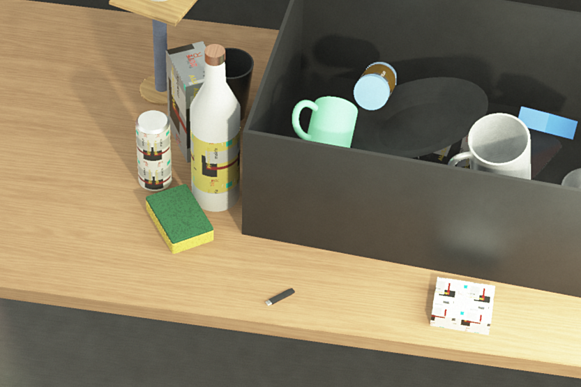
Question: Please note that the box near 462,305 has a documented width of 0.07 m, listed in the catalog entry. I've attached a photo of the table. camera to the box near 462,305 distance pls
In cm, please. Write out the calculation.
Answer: True span ≈ 7.0 cm (from the question)
Opposite edges: (434, 301), (491, 310)
Span in pixels = √((491 - 434)² + (310 - 301)²) = 58 px
Focal length ≈ 1570 px
Depth = focal length × true span / span in pixels = 1570 × 7.0 / 58 = 189.5 cm
